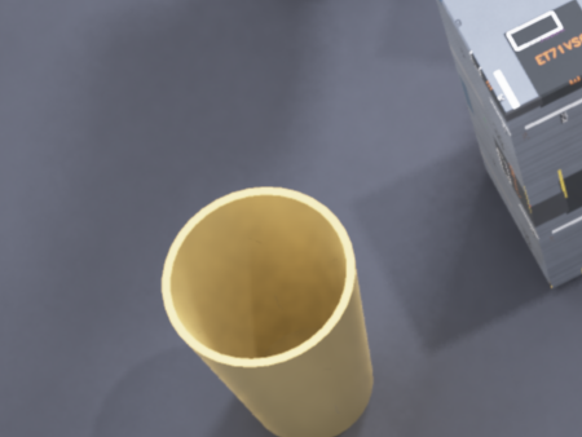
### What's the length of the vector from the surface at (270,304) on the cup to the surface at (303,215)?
approx. 7.2cm

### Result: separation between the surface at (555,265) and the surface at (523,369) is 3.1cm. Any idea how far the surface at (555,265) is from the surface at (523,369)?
3.1cm

